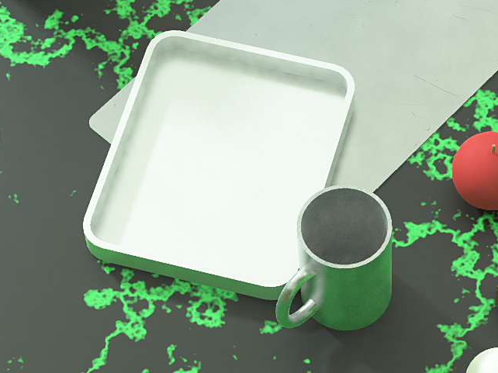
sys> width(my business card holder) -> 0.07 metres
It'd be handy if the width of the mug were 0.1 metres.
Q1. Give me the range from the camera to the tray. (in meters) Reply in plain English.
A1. Measured from the camera, the tray is 1.84 metres away.

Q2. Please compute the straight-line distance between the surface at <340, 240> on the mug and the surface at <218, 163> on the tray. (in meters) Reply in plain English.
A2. Measured point to point, the surface at <340, 240> on the mug and the surface at <218, 163> on the tray are 0.13 metres apart.

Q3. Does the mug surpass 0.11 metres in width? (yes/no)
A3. no

